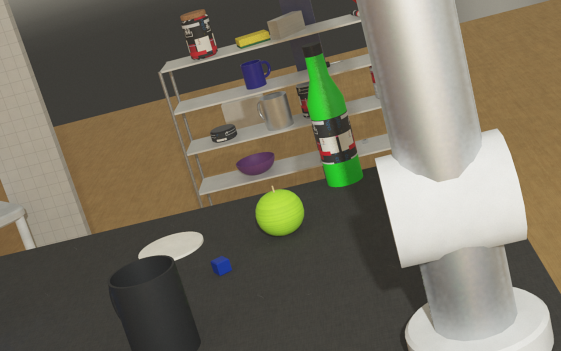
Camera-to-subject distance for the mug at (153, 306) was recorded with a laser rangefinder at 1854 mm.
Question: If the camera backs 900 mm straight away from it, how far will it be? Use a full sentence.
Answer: It works out to 2754 mm.

